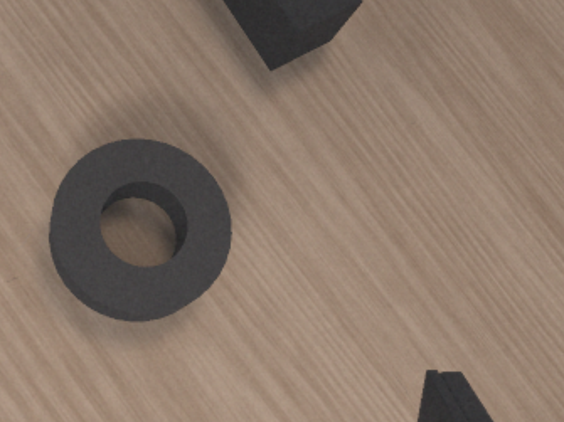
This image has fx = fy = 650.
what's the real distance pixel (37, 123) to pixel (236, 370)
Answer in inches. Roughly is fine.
5 inches

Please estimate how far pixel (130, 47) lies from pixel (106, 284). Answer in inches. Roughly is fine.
4 inches

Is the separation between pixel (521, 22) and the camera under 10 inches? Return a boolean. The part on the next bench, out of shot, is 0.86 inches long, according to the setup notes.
False

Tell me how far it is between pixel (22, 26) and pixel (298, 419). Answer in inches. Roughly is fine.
7 inches

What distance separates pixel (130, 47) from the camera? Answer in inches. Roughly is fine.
11 inches

